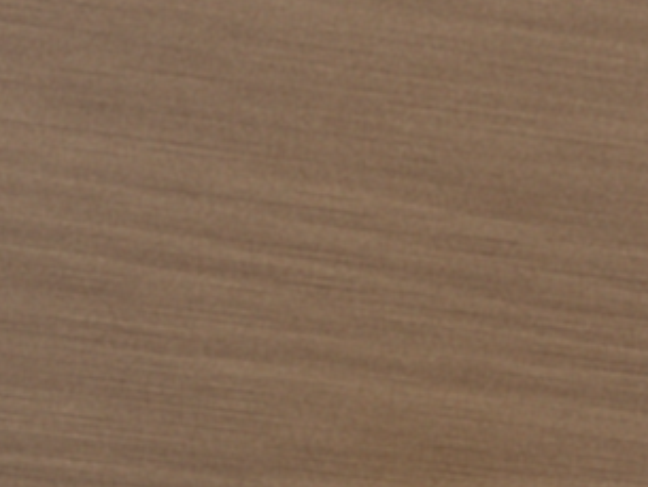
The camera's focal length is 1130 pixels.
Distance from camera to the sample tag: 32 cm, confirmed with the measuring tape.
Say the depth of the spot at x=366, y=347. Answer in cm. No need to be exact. 12 cm.
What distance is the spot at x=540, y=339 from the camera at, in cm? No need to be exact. 12 cm.
